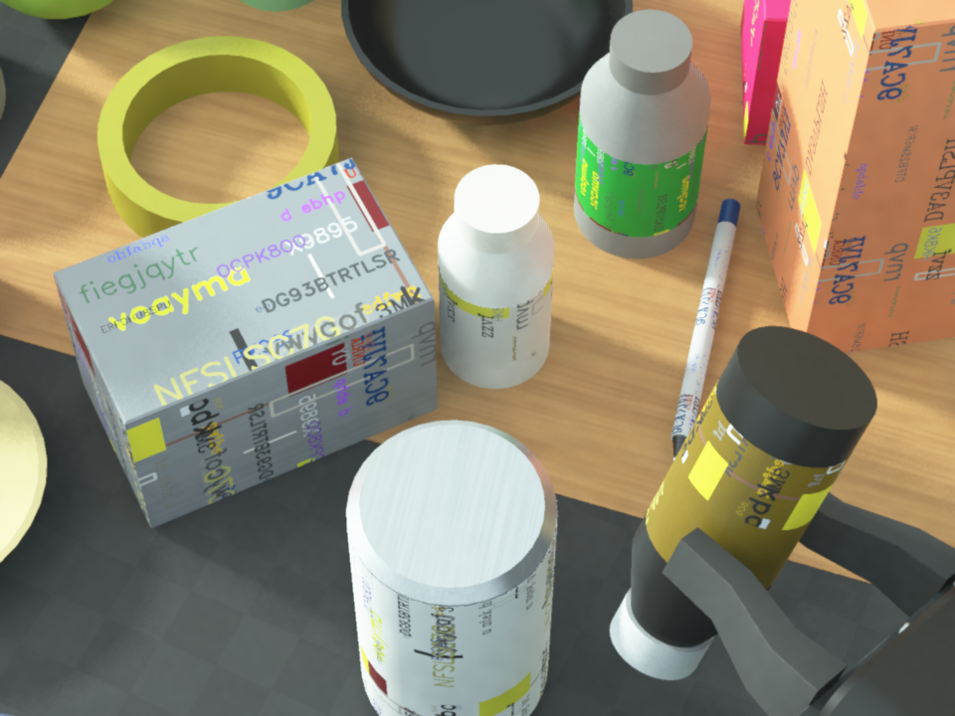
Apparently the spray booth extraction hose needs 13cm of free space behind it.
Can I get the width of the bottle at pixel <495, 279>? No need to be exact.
4cm

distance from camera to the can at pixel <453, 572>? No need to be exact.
Estimated at 70cm.

